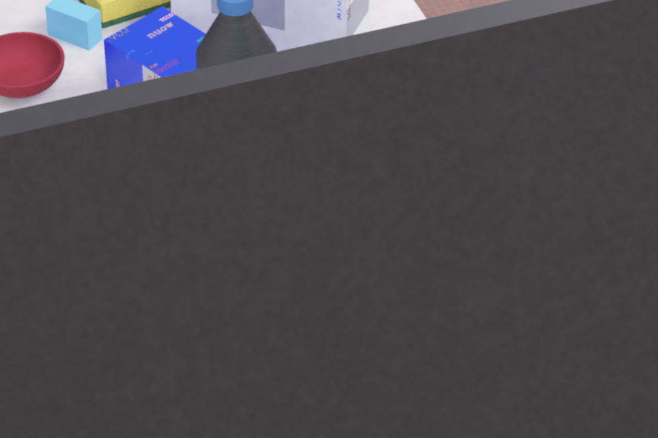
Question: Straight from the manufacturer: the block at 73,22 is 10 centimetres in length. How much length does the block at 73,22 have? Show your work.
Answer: True size = 10.0 cm (as stated)
So the length is 10.0 cm.
